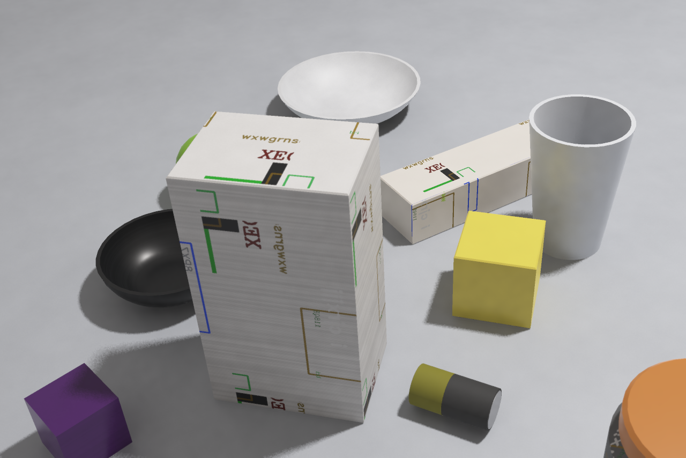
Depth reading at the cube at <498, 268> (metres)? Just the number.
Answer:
0.555
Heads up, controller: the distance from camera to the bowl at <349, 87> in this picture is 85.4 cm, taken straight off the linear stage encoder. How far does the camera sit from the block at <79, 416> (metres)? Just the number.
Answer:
0.488
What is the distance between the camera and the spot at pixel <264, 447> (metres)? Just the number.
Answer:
0.513
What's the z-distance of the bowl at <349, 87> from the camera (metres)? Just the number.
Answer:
0.854
